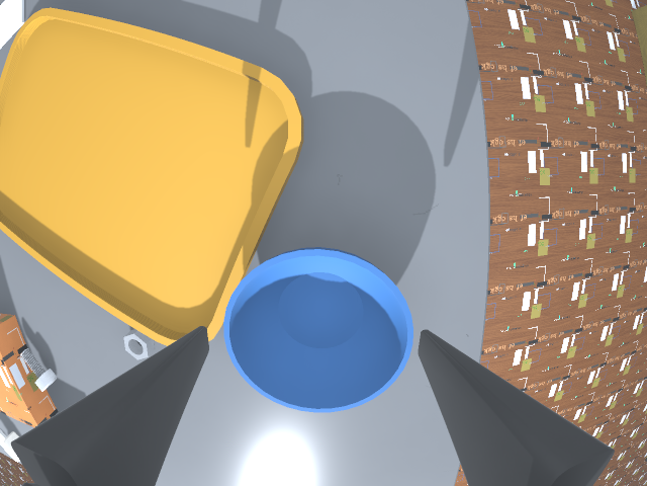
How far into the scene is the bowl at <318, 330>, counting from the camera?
19cm
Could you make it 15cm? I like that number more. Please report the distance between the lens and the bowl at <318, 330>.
19cm
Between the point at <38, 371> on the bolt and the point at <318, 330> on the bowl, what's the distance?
26.9cm
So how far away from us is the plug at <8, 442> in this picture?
24.6cm
